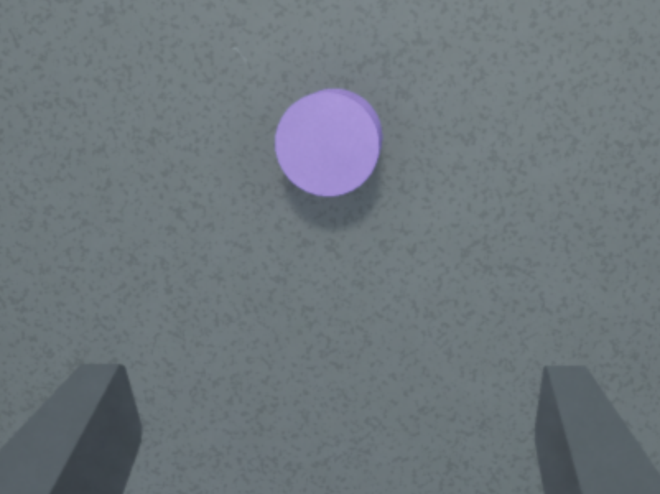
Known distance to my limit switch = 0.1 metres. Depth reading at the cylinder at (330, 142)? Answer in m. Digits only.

0.21

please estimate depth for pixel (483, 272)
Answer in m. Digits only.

0.237

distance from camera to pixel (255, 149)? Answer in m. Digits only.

0.235

